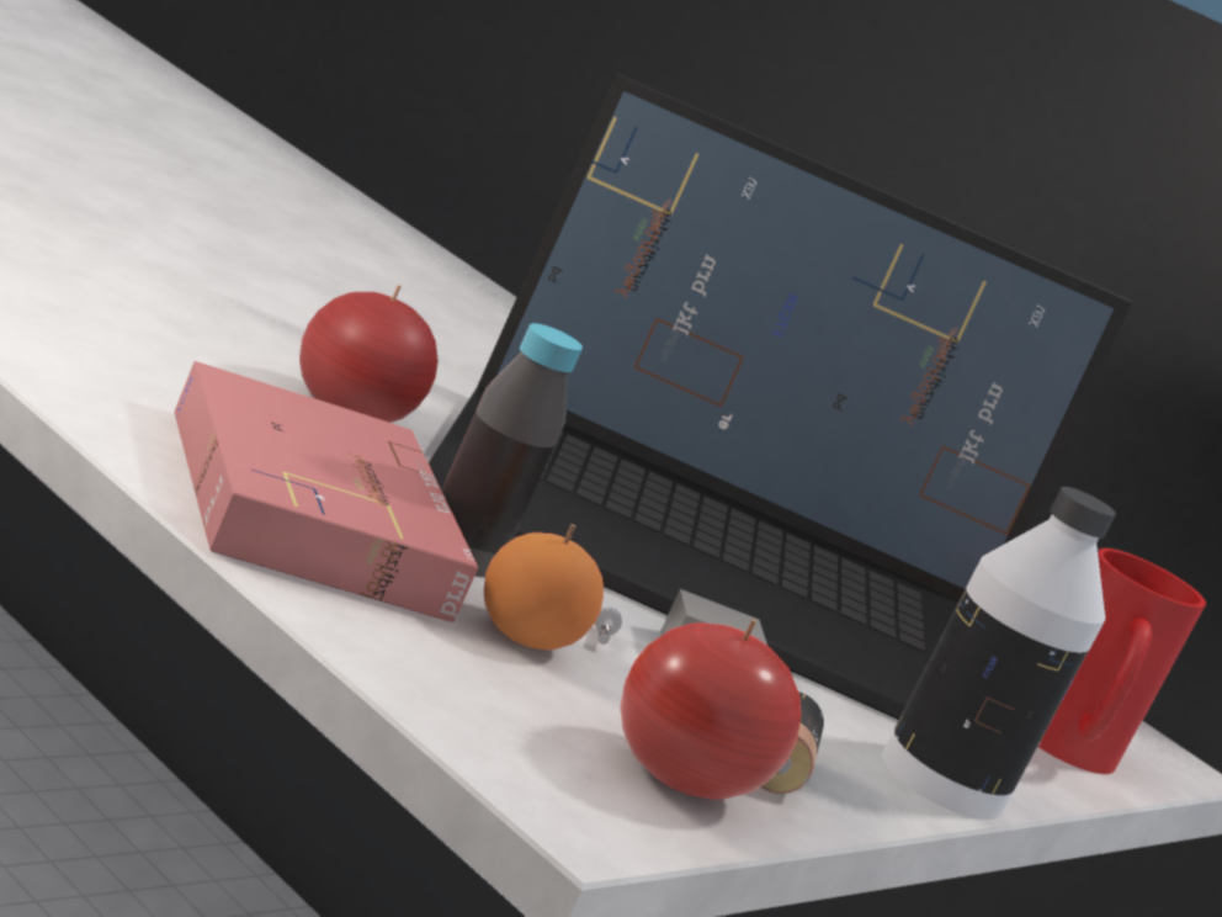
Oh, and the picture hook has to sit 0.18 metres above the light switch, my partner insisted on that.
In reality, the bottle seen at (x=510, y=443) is 0.04 metres wide.
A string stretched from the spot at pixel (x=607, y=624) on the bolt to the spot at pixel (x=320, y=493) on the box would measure 0.17 metres.
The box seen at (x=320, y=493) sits 1.26 metres from the camera.
